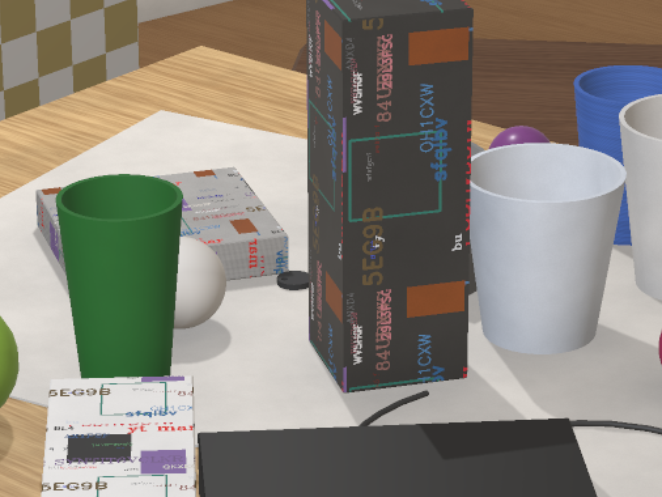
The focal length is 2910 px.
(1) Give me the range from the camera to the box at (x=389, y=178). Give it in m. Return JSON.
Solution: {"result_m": 1.52}
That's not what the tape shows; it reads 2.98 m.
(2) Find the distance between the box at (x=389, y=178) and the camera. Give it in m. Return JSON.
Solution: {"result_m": 2.98}
